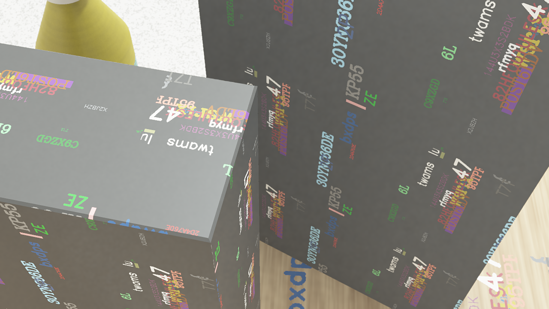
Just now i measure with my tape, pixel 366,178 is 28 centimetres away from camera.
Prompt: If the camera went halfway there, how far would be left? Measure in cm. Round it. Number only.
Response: 14

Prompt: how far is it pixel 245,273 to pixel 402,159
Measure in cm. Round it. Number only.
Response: 9

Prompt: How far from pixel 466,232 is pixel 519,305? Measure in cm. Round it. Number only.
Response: 12

